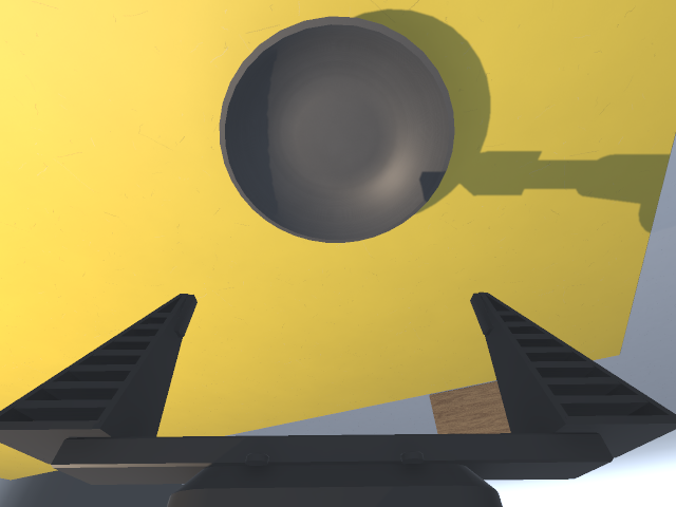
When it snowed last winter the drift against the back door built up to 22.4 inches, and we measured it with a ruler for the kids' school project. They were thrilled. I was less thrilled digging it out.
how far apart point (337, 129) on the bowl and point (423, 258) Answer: 5.7 inches.
